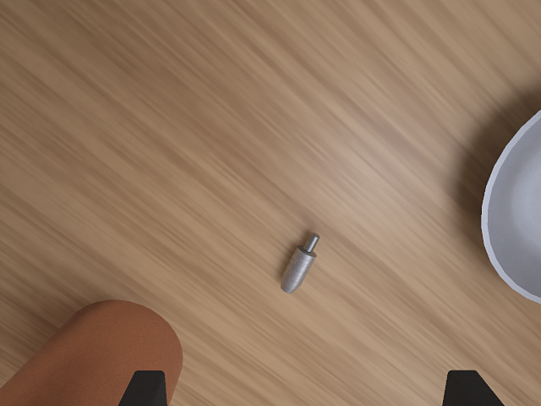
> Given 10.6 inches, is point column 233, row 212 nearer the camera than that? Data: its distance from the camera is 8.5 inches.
Yes
